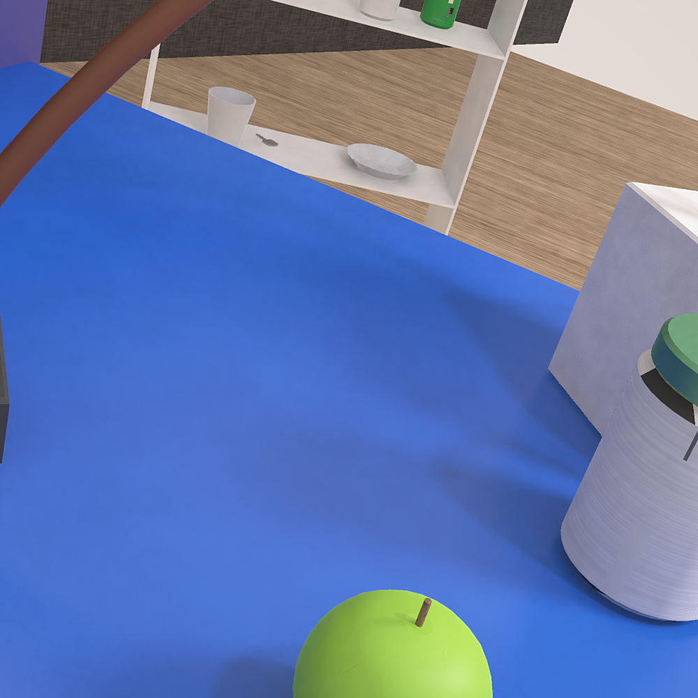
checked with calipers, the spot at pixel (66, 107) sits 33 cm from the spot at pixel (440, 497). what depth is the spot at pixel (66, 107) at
approximately 58.2 cm
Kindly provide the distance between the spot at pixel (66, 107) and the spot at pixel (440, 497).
33 cm
